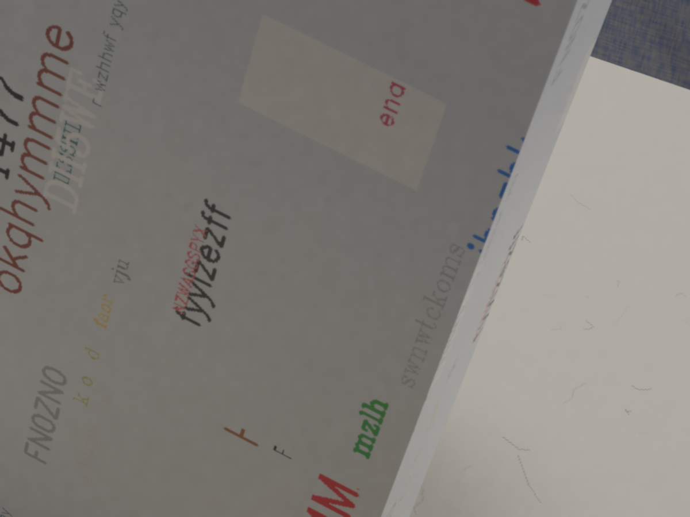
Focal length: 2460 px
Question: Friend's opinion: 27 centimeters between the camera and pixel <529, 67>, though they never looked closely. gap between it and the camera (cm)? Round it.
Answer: The distance between the lens and pixel <529, 67> is 58 centimeters.

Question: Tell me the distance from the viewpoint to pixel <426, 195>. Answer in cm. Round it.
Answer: The range from the camera to pixel <426, 195> is 61 centimeters.

